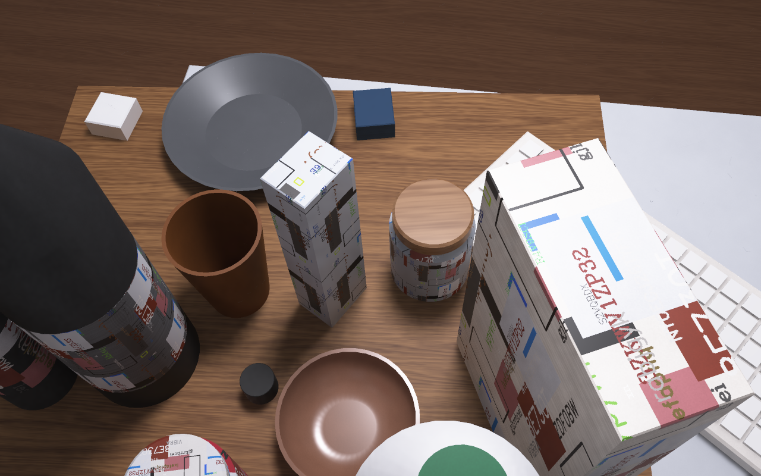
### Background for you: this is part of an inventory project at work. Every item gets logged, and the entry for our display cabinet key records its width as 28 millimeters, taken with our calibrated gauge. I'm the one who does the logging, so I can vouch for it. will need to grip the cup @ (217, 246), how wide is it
Around 70 millimeters, I'd say.

